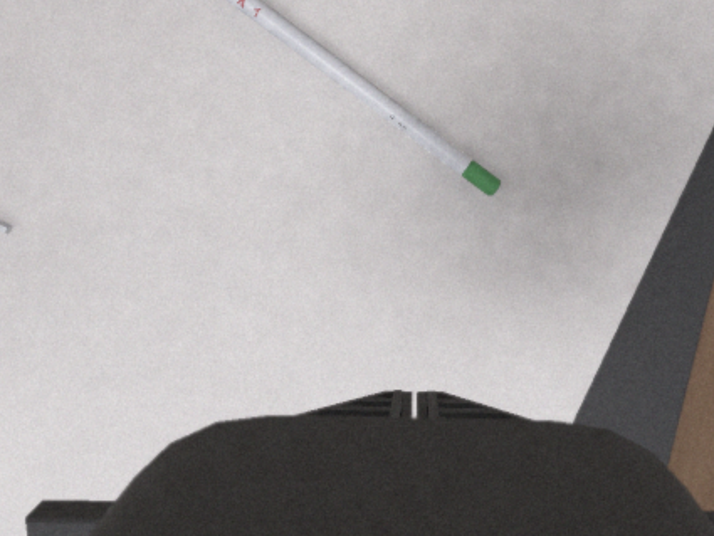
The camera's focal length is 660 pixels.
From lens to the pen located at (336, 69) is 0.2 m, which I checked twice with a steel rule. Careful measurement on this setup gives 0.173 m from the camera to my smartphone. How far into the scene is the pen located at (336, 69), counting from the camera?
0.2 m.
